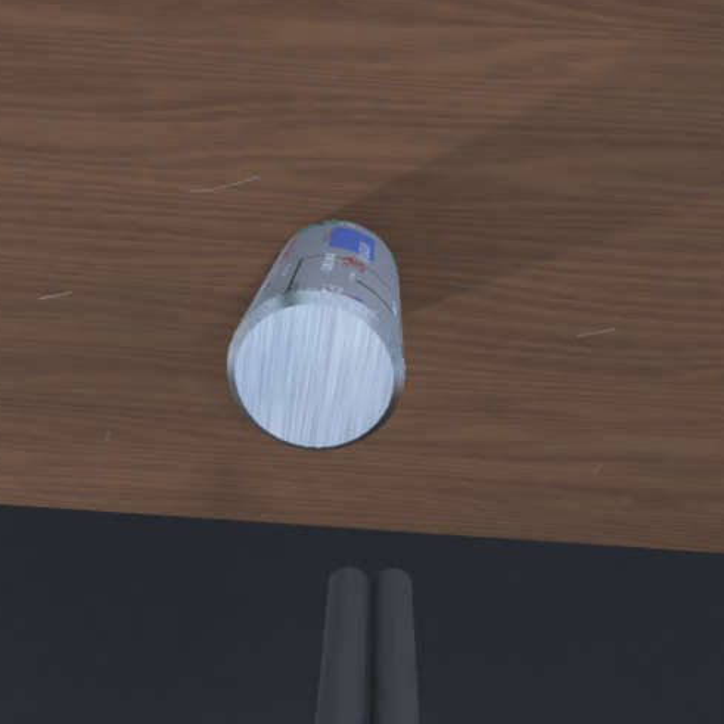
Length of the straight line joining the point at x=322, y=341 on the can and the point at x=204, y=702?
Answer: about 59.5 cm
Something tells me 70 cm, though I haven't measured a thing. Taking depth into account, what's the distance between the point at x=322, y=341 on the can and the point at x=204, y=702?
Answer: about 59.5 cm
